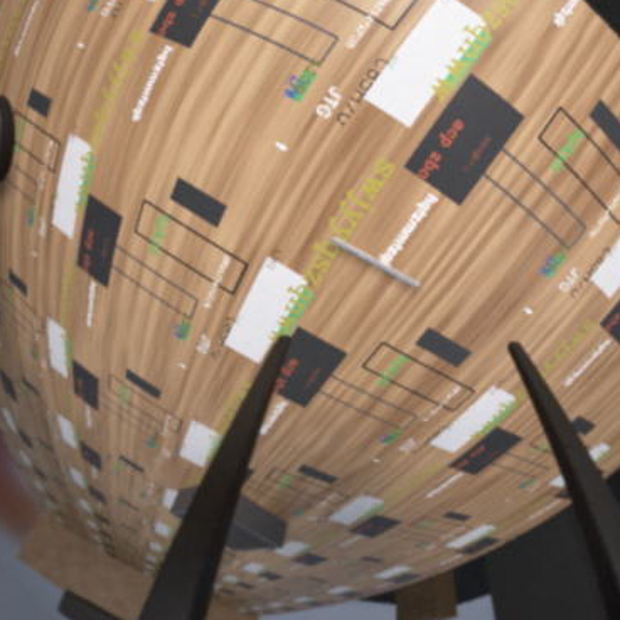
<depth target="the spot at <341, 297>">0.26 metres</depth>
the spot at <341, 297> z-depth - 0.26 metres
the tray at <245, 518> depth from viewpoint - 0.419 metres
